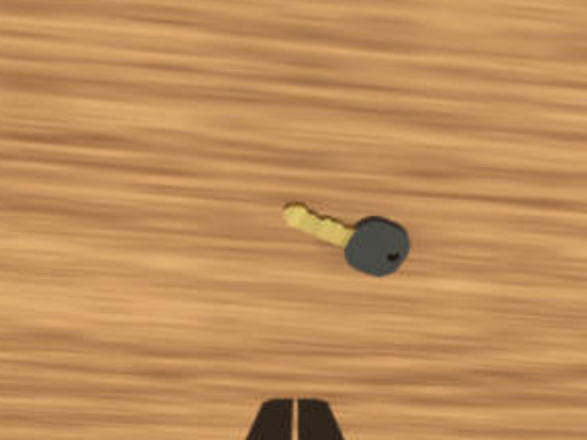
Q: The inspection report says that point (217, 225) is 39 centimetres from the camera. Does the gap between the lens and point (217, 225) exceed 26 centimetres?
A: Yes.
